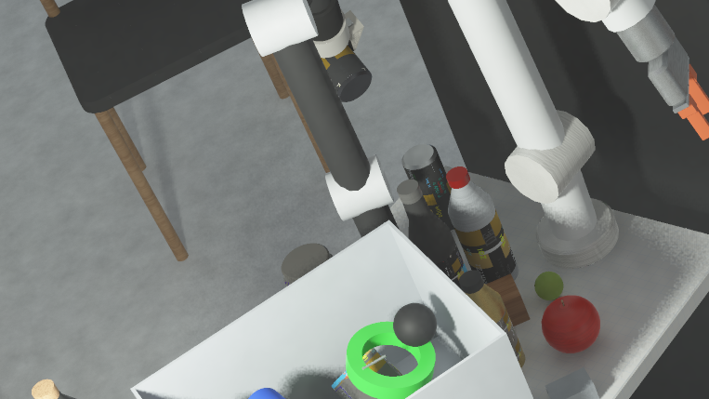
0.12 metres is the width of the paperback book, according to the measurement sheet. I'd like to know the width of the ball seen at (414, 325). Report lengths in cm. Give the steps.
Distance from the camera: about 251.3 cm
Edges: (393, 325), (436, 325)
Apparent size = 436 - 393 = 43 px
Focal length: about 1960 px
Actual size = distance from the camera * apparent size / focal length = 251.3 * 43 / 1960 = 5.5 cm
